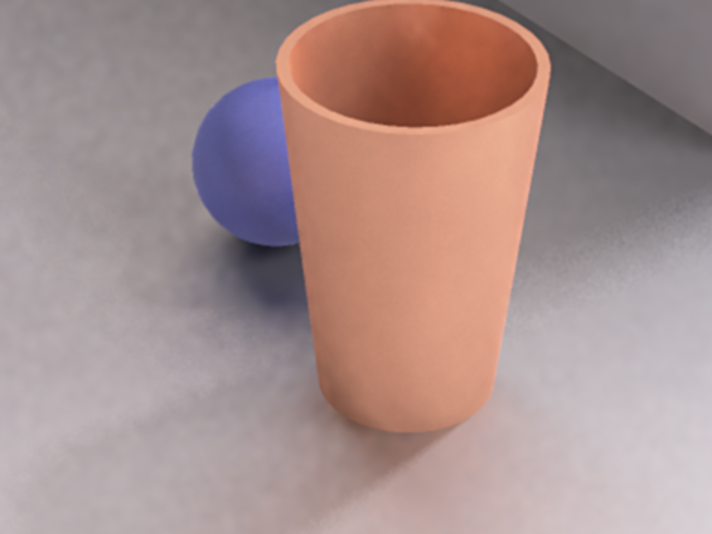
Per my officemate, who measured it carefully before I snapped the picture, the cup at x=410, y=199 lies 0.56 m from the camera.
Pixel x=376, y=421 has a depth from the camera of 0.61 m.
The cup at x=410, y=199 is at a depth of 0.56 m.
